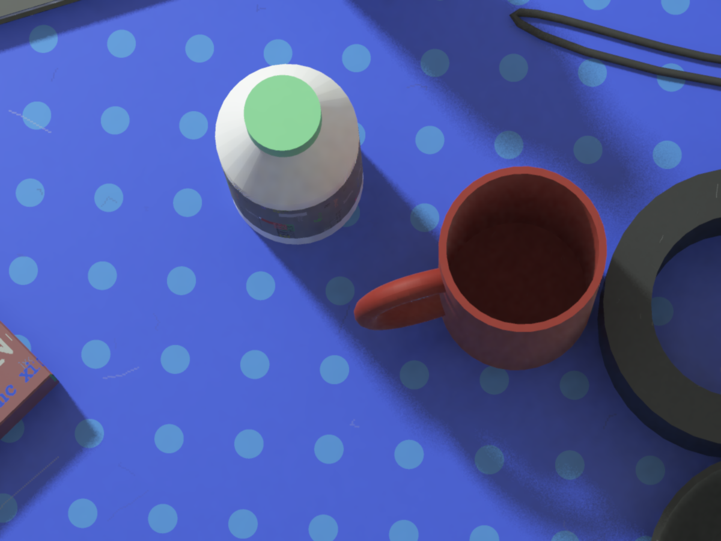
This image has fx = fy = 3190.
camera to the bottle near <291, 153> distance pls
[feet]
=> Approximately 4.1 ft.
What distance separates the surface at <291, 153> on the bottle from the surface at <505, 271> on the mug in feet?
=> Approximately 0.5 ft.
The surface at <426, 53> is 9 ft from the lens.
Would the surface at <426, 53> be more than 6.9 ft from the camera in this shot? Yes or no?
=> Yes.
